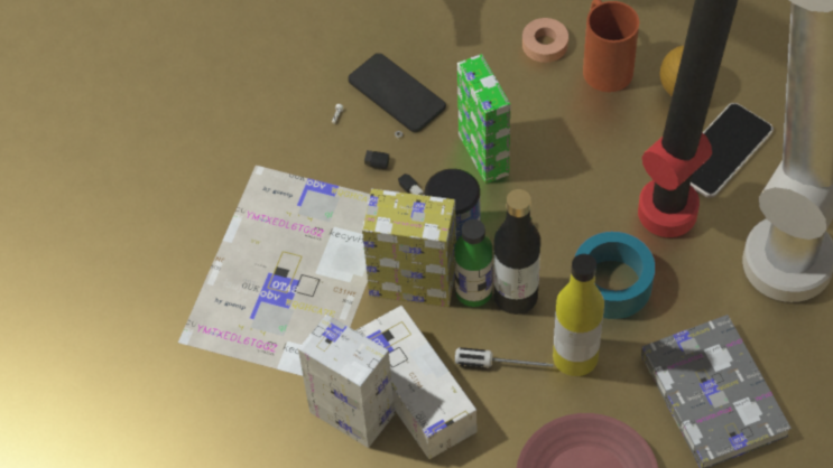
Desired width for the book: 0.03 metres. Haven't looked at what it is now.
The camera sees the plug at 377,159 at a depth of 2.5 metres.
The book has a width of 0.13 metres.
